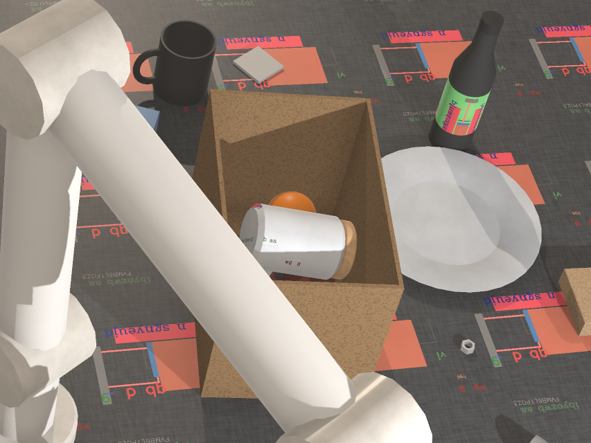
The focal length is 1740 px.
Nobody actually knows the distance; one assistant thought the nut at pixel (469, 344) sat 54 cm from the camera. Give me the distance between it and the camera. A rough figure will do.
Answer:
220 cm
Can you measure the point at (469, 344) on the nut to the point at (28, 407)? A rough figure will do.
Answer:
60 cm
